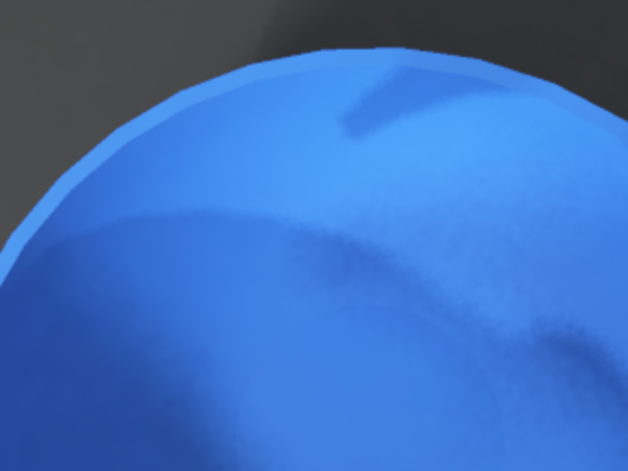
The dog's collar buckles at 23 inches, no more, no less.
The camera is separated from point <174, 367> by 7 inches.
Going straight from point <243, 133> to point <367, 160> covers 1 inch.
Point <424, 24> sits 8 inches from the camera.
